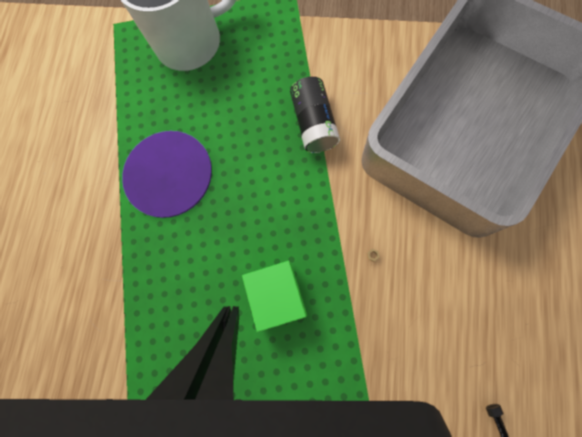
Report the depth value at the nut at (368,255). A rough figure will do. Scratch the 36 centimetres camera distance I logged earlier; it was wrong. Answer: ~32 centimetres
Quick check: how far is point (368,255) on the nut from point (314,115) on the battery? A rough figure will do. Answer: ~13 centimetres
